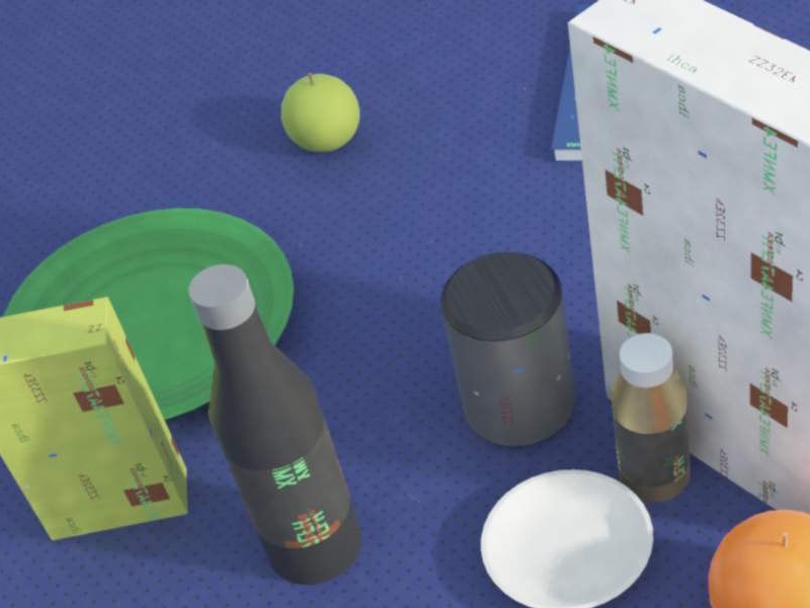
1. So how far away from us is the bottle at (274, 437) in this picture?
83.3 cm
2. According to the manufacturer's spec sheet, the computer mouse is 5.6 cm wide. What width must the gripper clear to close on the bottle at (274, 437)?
5.8 cm
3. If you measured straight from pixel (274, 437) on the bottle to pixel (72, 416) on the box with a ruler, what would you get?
14.6 cm
